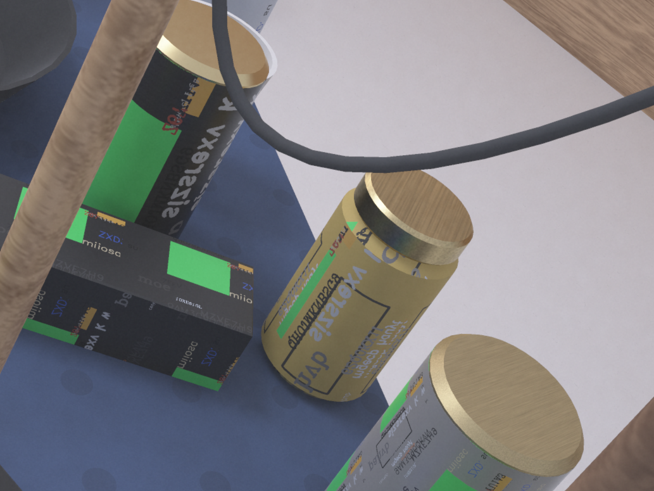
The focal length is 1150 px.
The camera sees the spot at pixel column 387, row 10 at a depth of 272.4 cm.
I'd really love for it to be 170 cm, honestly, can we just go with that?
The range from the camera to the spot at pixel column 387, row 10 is 272.4 cm.
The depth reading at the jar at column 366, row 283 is 53.2 cm.
